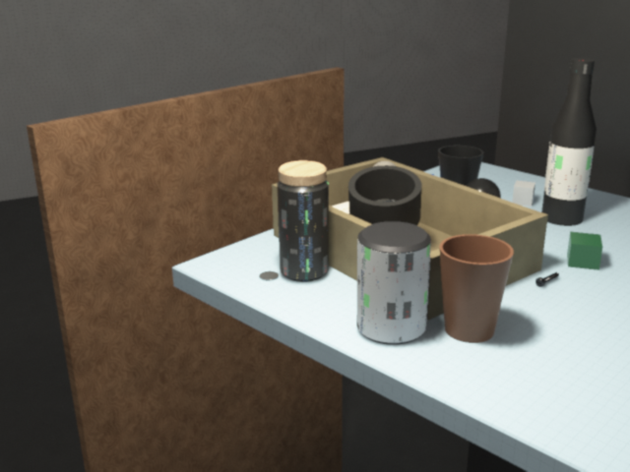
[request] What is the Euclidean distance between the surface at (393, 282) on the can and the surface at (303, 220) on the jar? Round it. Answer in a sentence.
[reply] Measured in 3D, the distance from the surface at (393, 282) on the can to the surface at (303, 220) on the jar is 17 centimeters.
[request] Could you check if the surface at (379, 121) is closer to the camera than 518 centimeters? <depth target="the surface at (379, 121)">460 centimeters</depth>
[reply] yes
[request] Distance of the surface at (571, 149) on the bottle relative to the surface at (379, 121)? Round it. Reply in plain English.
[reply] Straight-line distance, the surface at (571, 149) on the bottle to the surface at (379, 121): 368 centimeters.
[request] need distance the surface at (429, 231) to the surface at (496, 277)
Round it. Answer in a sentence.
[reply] The segment joining the surface at (429, 231) and the surface at (496, 277) has a length of 30 centimeters.
